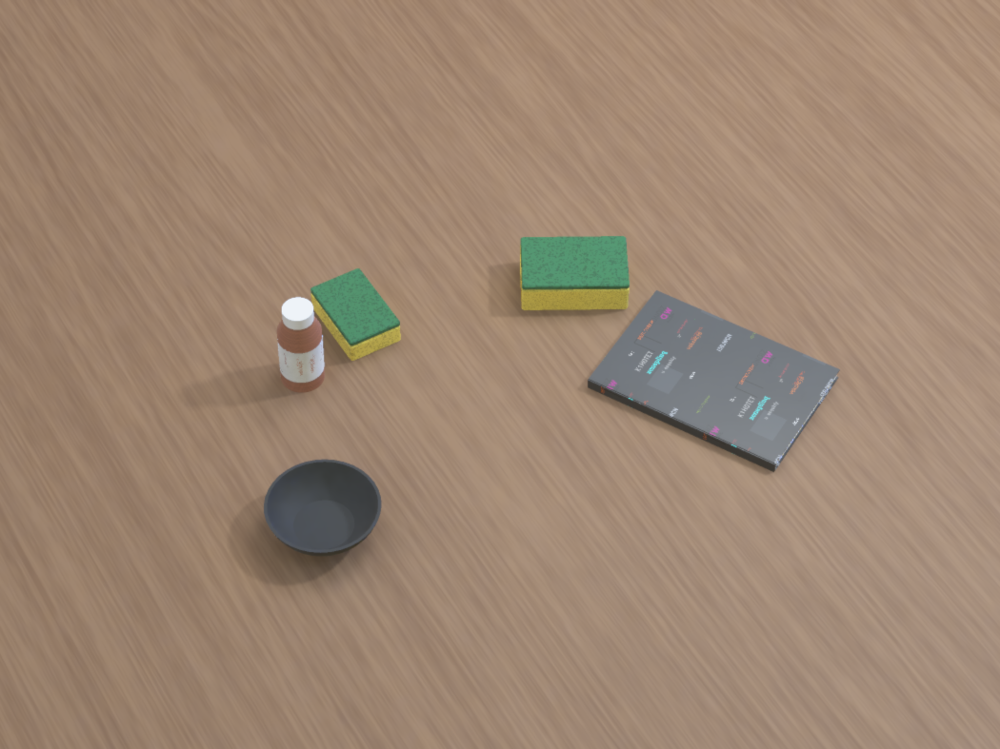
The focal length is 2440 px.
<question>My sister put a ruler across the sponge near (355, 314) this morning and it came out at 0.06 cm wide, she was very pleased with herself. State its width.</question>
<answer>I think there's been a mix-up: it looks like 0.06 metres, not 0.06 cm.</answer>
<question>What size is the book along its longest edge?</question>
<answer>0.2 metres</answer>
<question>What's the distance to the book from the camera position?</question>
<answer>2.36 metres</answer>
